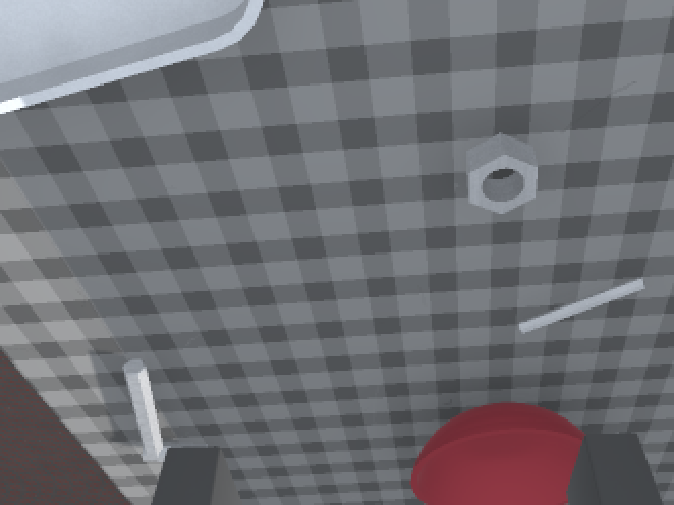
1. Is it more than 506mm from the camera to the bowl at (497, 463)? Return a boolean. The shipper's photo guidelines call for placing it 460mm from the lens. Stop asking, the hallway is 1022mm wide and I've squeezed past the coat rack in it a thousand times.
False.
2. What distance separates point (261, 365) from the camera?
288mm.
